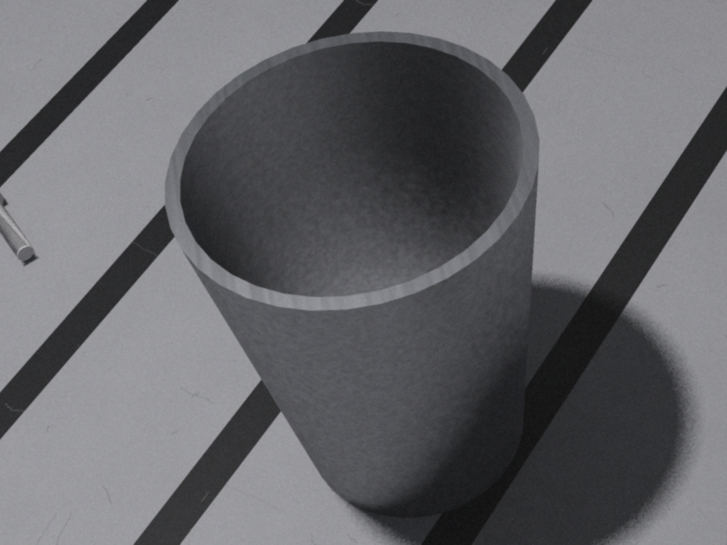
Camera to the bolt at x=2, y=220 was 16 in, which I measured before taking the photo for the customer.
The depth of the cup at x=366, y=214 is 13.2 in.
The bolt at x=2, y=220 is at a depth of 16 in.
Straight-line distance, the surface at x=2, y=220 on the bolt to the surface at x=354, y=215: 4.6 in.
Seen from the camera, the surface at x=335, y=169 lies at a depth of 12.8 in.
